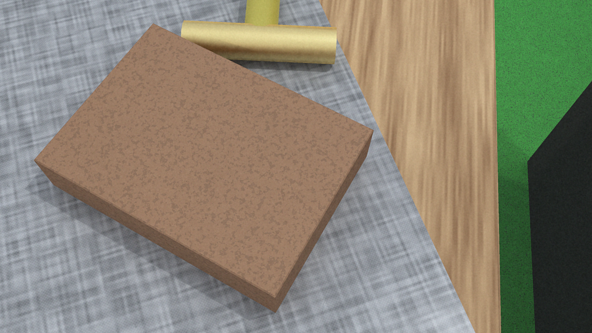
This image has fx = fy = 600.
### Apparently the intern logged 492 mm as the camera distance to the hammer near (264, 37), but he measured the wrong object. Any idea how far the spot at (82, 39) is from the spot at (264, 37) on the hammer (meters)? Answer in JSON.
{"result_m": 0.141}

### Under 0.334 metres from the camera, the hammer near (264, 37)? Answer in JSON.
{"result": false}

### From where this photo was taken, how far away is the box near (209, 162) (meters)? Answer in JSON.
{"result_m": 0.363}

